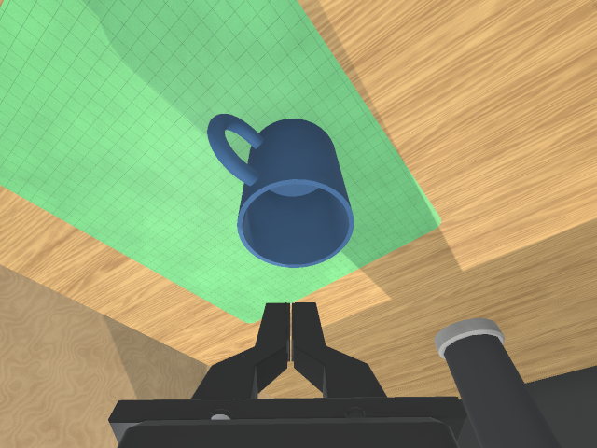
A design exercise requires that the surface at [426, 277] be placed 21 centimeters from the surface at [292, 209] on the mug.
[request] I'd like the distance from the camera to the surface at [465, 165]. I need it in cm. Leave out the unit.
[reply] 26
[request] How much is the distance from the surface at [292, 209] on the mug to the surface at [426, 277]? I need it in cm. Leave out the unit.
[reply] 20.1
